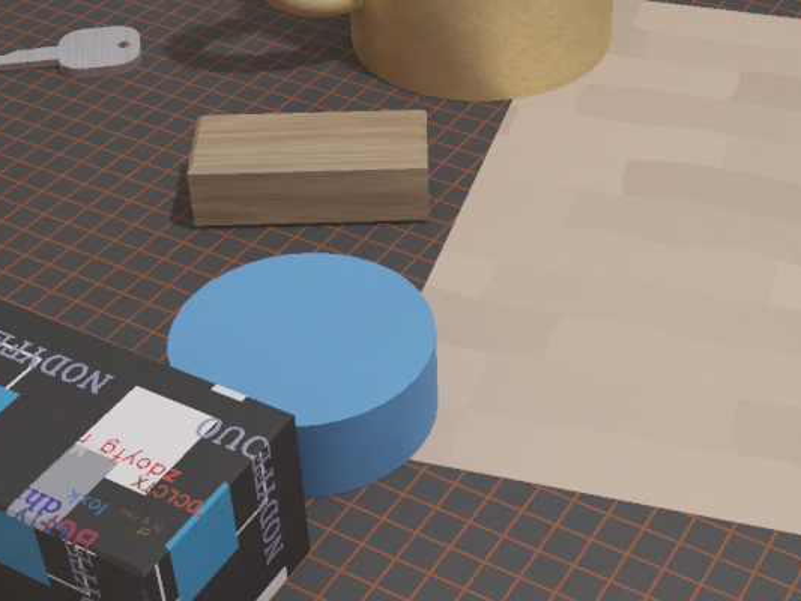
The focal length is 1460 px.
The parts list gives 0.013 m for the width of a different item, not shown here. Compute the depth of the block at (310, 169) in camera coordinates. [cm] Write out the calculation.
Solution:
Physical size ≈ 3.0 cm
Opposite edges: (306, 112), (308, 222)
Size in the image = √((308 − 306)² + (222 − 112)²) = 110 px
Depth = focal length × physical size ÷ size in the image = 1460 × 3.0 ÷ 110 = 39.8 cm
